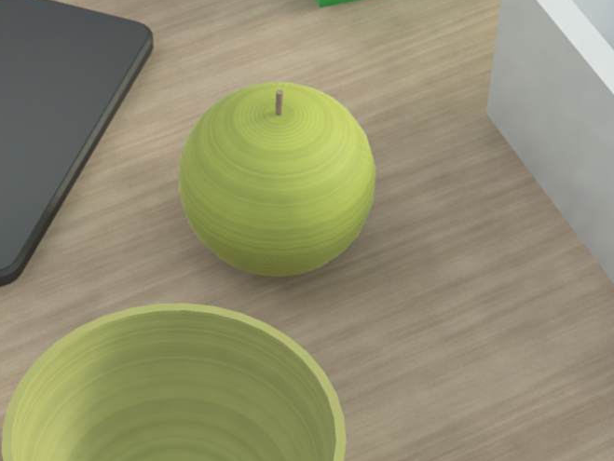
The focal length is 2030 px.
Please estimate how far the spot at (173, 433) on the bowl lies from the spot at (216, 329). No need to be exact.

0.04 metres

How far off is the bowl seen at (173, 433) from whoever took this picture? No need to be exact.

0.67 metres

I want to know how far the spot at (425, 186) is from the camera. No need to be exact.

0.75 metres

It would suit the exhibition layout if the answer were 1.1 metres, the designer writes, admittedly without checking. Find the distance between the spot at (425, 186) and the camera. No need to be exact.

0.75 metres

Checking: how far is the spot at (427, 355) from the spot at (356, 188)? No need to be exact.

0.06 metres

